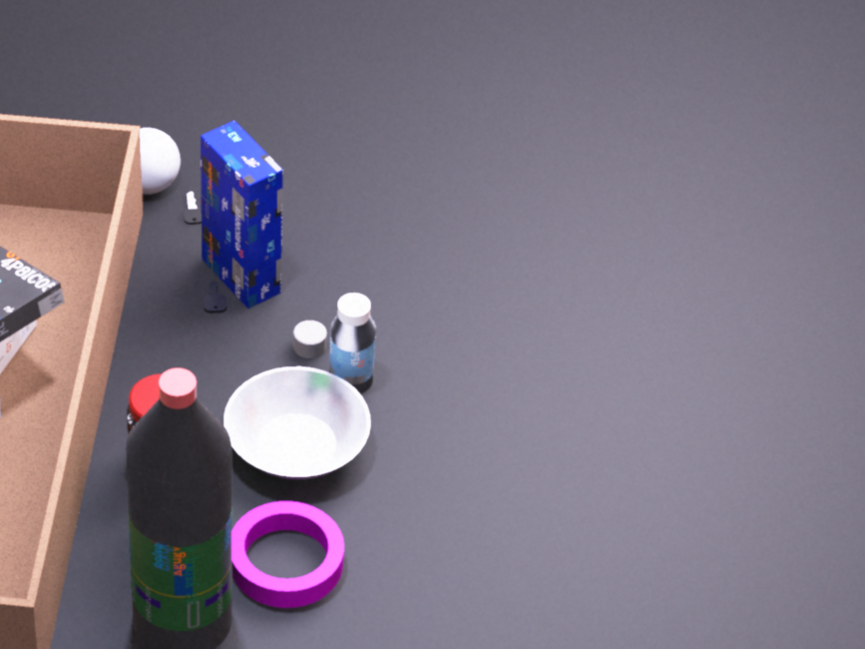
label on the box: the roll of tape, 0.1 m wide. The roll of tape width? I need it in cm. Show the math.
True size = 10.0 cm (from the question)
There's nothing to calculate: the width is 10.0 cm.
